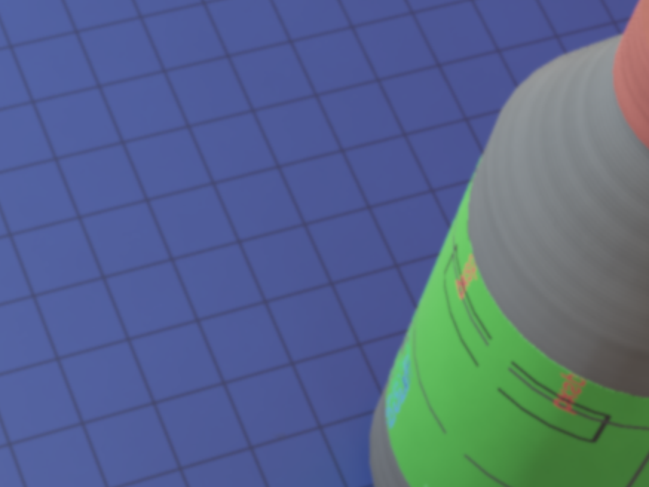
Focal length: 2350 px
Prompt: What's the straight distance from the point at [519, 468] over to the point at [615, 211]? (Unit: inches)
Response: 2.2 in

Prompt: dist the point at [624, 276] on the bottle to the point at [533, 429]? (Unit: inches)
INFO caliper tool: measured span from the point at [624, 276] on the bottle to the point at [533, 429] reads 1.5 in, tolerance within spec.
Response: 1.5 in

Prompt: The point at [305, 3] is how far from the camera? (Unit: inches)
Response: 17.1 in

